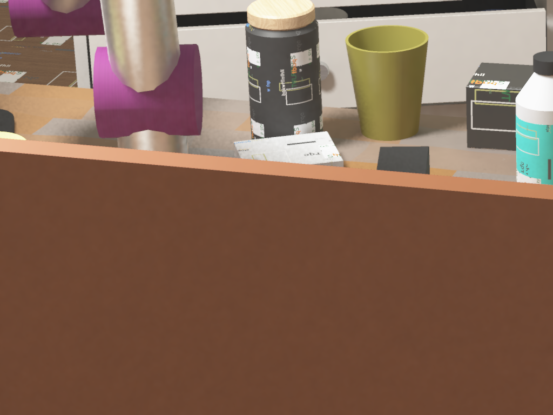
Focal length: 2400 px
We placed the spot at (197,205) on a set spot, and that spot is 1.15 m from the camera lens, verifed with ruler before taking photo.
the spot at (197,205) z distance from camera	1.15 m.
